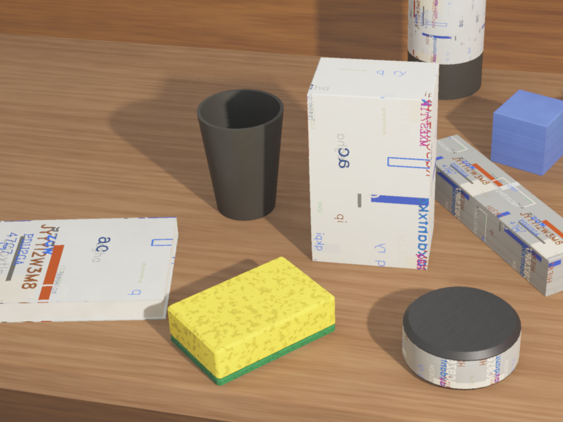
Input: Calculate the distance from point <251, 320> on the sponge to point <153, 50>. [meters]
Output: 0.548
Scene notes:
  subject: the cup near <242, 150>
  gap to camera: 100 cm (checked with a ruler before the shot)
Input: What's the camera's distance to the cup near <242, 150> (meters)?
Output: 1
